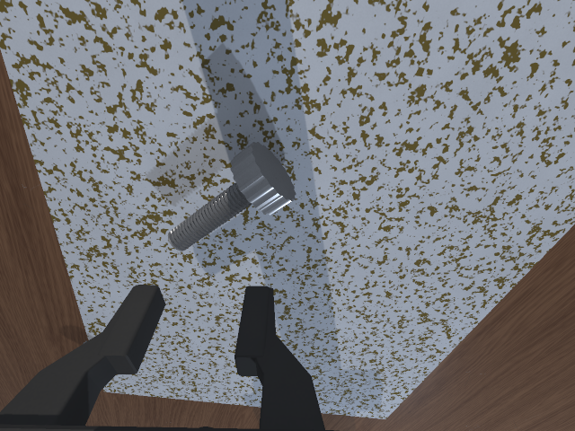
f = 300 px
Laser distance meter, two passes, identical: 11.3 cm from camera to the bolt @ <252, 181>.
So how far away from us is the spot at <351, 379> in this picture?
approximately 25.6 cm
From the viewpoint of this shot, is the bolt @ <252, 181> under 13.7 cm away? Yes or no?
yes
